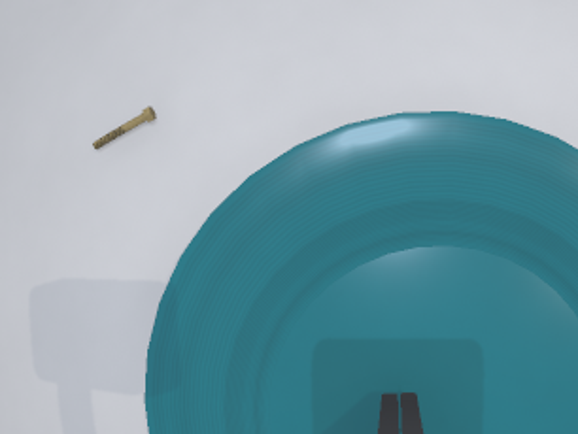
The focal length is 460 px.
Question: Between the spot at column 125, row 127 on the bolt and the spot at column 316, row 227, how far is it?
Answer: Going straight from the spot at column 125, row 127 on the bolt to the spot at column 316, row 227 covers 0.1 m.

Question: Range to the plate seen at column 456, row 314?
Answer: Seen from the camera, the plate seen at column 456, row 314 lies at a depth of 0.156 m.

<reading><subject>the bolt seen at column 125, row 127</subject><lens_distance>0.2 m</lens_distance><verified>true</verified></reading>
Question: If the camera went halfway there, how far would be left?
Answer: It works out to 0.1 m.

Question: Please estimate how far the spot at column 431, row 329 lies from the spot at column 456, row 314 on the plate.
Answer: The spot at column 456, row 314 on the plate and the spot at column 431, row 329 are 0.011 m apart.

